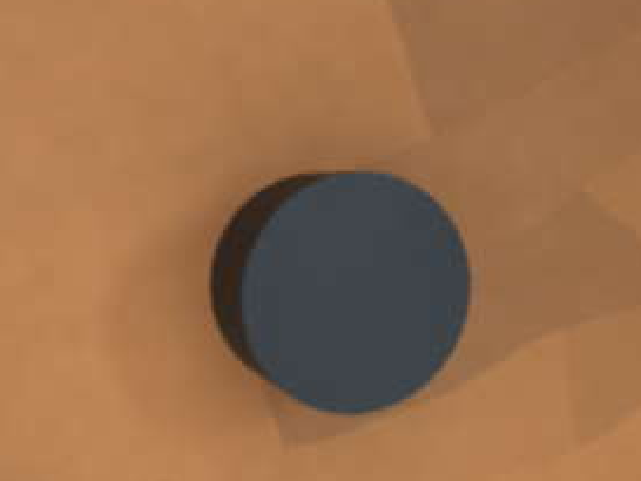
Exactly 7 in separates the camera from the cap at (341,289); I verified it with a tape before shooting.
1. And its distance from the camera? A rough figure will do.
7 in.
